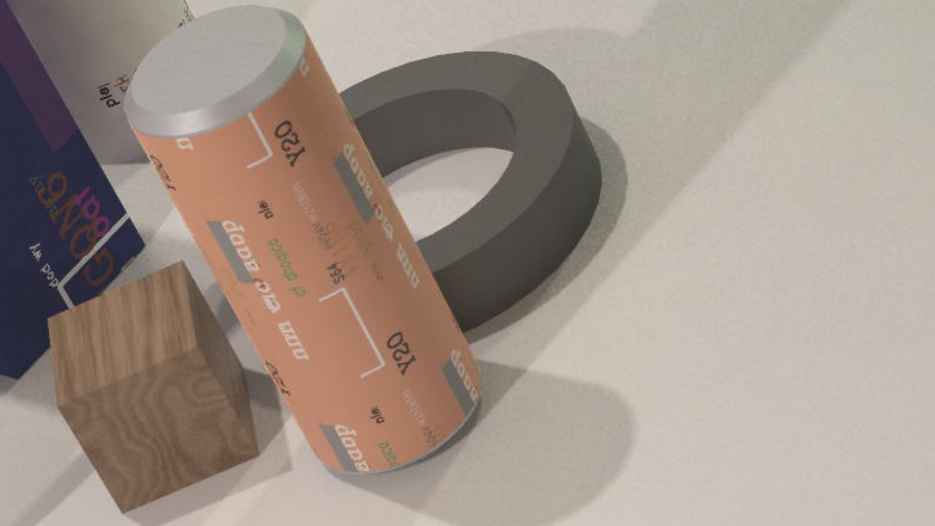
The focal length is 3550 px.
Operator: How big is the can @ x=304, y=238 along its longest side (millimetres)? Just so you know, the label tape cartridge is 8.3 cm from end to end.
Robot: 140 mm
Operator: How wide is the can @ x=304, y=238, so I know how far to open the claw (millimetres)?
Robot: 52 mm
